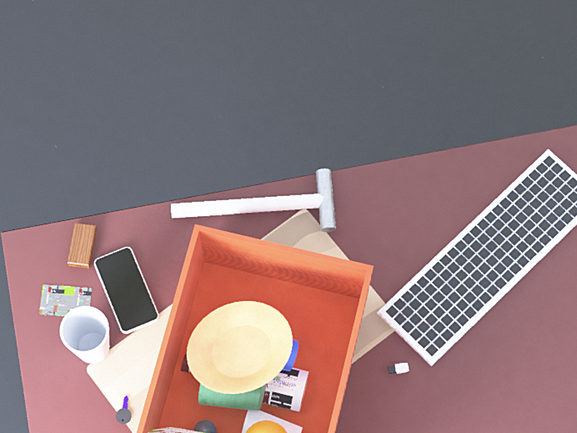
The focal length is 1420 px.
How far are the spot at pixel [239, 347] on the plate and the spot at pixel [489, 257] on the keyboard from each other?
1.6ft
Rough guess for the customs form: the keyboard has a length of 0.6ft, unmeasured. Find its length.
1.4ft
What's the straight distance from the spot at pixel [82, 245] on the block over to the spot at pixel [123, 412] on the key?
1ft
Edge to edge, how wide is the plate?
0.6ft
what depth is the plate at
7.5ft
